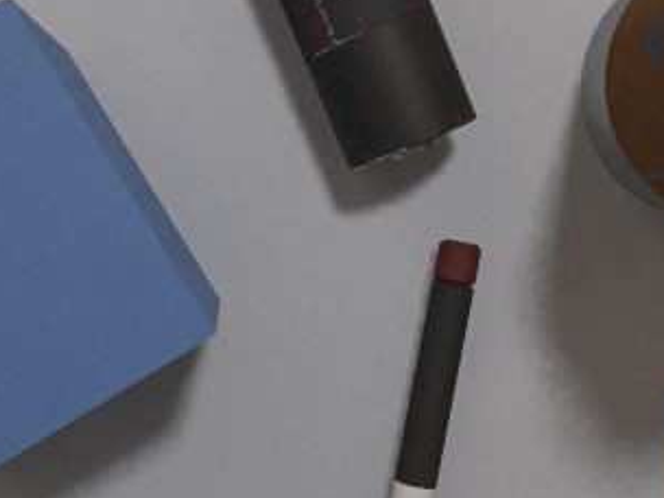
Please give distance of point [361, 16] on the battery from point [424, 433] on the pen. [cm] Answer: 8.1 centimeters
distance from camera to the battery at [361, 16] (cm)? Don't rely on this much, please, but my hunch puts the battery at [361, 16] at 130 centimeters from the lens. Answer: 19.4 centimeters
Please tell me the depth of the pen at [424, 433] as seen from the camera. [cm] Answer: 21.5 centimeters
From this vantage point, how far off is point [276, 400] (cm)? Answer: 22.1 centimeters
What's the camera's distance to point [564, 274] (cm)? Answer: 22.5 centimeters
